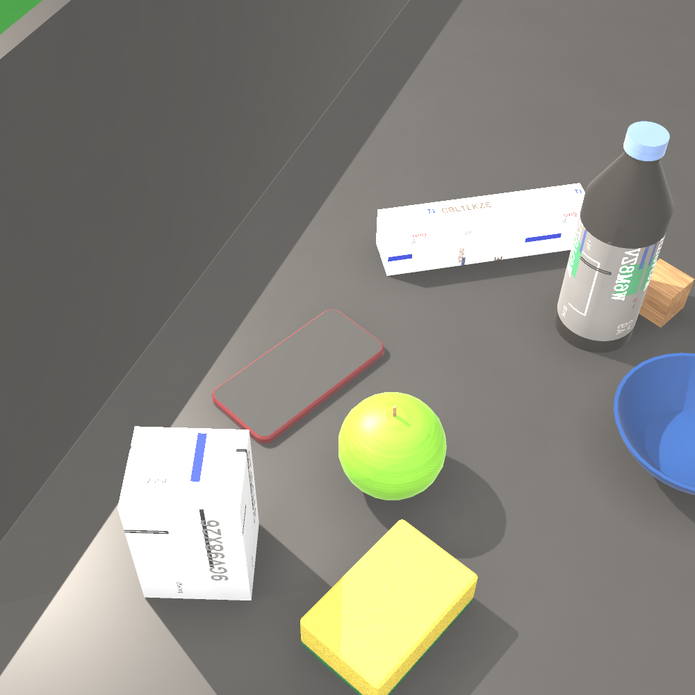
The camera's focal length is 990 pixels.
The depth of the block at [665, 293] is 83.8 cm.
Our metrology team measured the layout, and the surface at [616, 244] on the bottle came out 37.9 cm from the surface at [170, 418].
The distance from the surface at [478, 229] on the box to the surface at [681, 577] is 35 cm.
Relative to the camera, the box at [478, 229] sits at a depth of 89.4 cm.
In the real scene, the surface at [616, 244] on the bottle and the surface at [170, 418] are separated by 37.9 cm, point to point.
